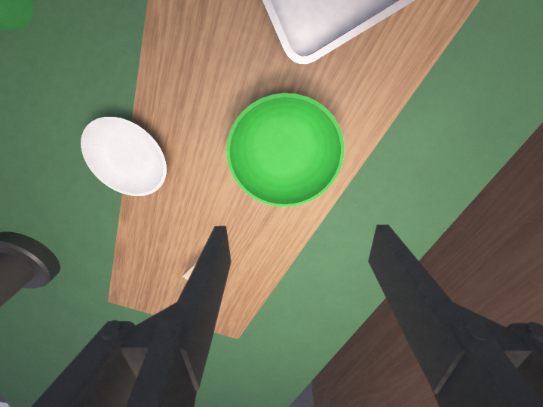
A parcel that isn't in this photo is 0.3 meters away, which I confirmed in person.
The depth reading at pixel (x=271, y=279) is 0.33 meters.
